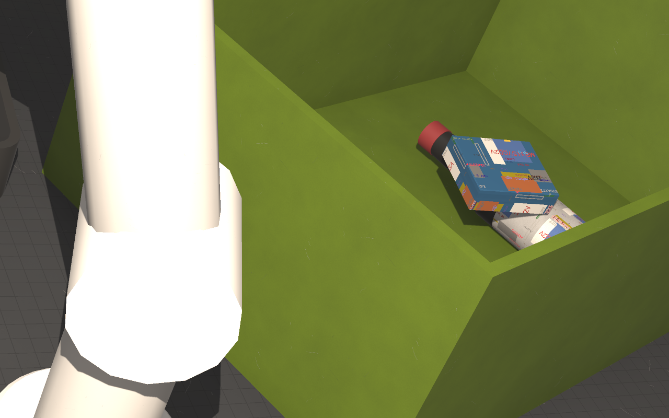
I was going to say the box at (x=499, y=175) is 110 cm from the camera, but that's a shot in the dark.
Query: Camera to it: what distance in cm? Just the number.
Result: 134.9
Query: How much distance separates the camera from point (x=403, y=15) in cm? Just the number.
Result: 149.5
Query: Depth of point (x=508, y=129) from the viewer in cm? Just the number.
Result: 160.2
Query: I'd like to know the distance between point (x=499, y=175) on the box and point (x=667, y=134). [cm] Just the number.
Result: 26.4
